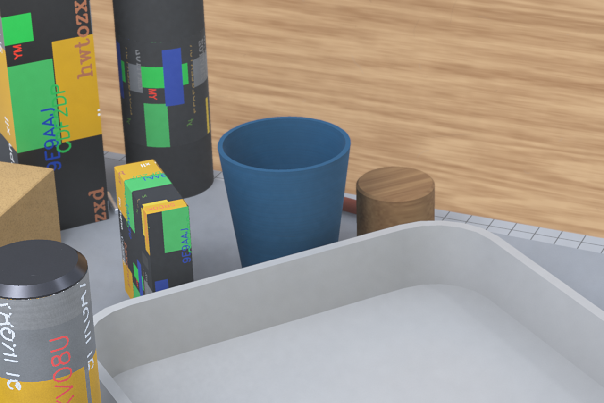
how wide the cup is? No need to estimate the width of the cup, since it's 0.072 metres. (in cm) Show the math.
Actual size ≈ 7.2 cm (given)
So the width is 7.2 cm.
